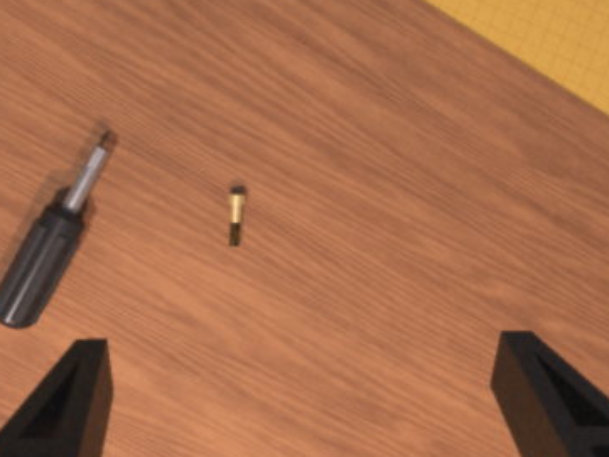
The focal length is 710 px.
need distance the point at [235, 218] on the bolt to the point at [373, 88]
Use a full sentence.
As the crow flies, the point at [235, 218] on the bolt to the point at [373, 88] is 8.7 centimeters.
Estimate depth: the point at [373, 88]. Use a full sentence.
The distance from the camera to the point at [373, 88] is 32.8 centimeters.
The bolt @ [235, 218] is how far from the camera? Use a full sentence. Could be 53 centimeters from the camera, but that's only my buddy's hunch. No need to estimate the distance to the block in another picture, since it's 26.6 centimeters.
The bolt @ [235, 218] is at a depth of 32 centimeters.
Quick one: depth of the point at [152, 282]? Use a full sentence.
The camera is separated from the point at [152, 282] by 32.4 centimeters.
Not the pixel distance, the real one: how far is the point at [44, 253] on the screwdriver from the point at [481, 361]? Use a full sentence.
In the real scene, the point at [44, 253] on the screwdriver and the point at [481, 361] are separated by 20.9 centimeters, point to point.
